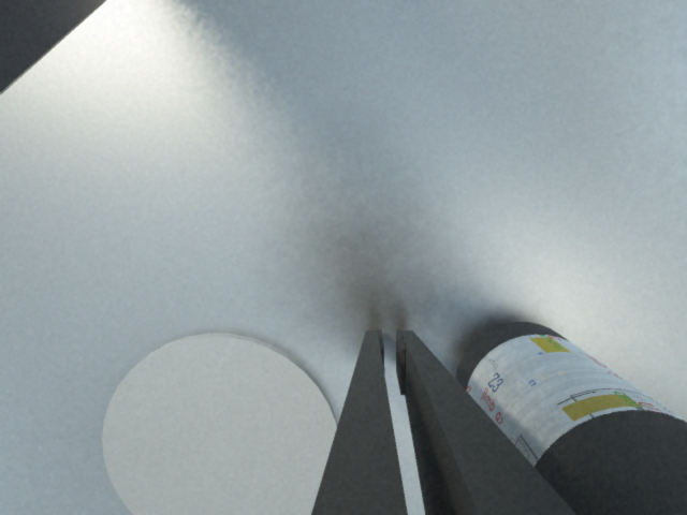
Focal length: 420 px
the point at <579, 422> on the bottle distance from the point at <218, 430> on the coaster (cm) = 13
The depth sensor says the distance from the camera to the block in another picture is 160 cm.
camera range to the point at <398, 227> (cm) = 16
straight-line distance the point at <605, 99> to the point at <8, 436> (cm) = 26.8
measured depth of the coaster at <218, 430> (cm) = 17
